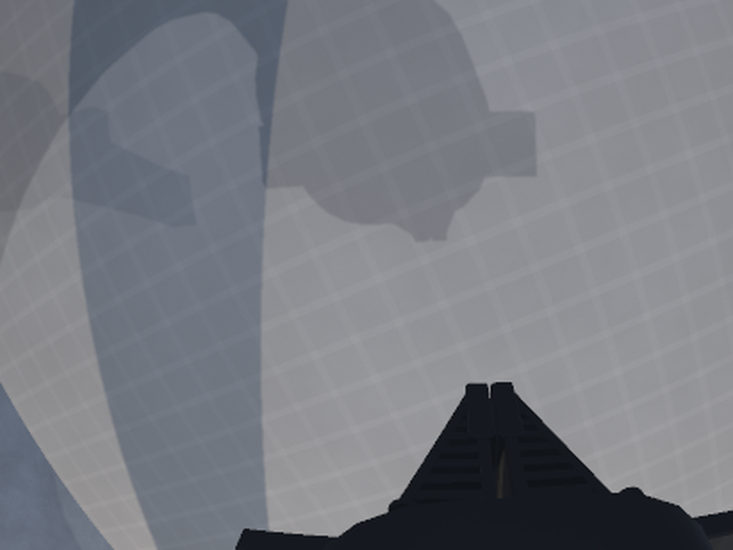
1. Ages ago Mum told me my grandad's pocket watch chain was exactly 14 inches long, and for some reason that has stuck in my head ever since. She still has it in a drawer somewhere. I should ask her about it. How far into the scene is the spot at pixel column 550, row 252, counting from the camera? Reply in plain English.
Estimated at 7.9 inches.
